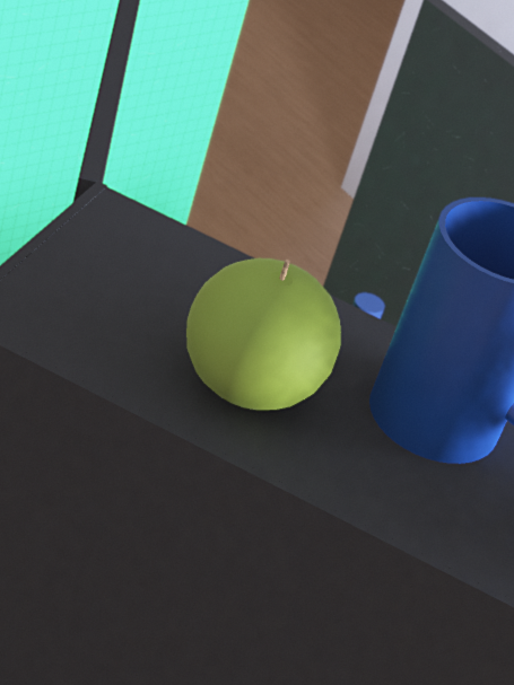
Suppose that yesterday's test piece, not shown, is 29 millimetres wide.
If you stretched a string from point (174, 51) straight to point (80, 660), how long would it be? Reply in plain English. A string stretched from point (174, 51) to point (80, 660) would measure 1047 millimetres.
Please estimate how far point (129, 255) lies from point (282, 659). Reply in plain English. Straight-line distance, point (129, 255) to point (282, 659): 222 millimetres.
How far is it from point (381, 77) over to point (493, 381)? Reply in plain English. The vector from point (381, 77) to point (493, 381) has a length of 2983 millimetres.
